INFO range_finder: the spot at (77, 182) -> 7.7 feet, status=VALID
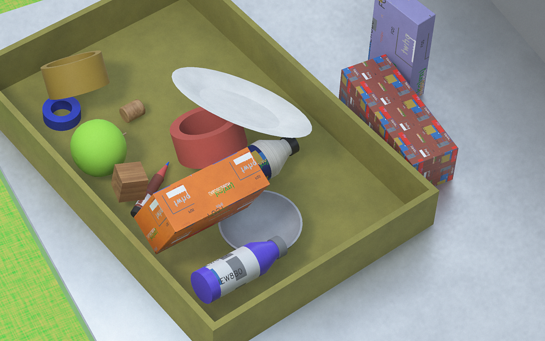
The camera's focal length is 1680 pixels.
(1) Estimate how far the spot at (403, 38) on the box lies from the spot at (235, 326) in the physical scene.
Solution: Roughly 1.8 feet
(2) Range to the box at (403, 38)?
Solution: Roughly 8.2 feet
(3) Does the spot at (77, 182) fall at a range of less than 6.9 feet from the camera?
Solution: No
